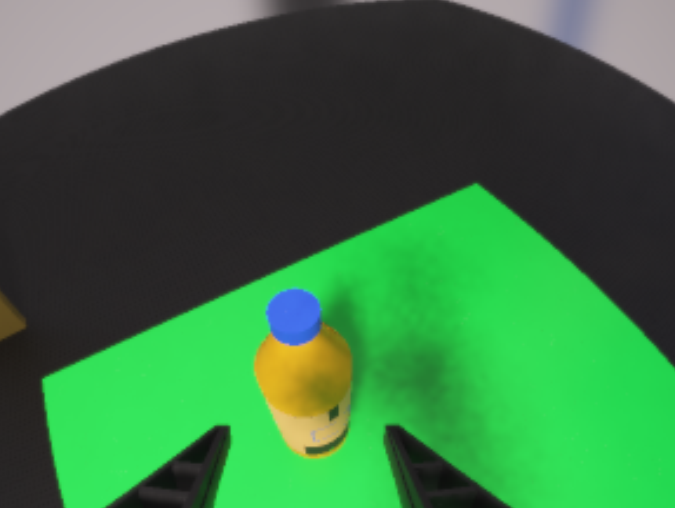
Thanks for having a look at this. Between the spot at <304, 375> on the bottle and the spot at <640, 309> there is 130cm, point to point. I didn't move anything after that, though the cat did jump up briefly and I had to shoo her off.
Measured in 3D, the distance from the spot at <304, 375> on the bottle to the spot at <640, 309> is 130cm.
